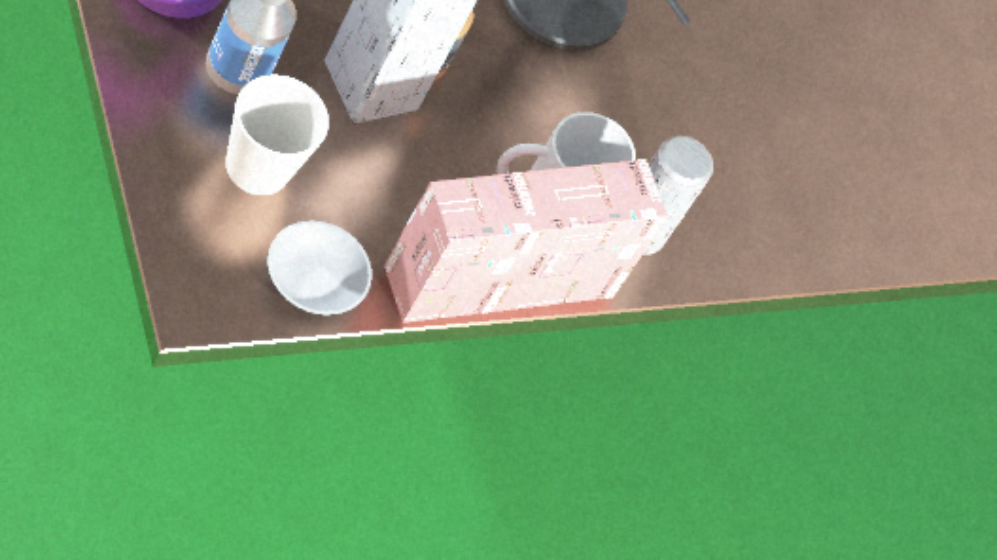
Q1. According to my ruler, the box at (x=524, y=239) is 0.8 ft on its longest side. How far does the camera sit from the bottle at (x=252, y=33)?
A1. 9.8 ft

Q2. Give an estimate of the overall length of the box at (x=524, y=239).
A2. 0.8 ft

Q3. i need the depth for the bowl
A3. 9.7 ft

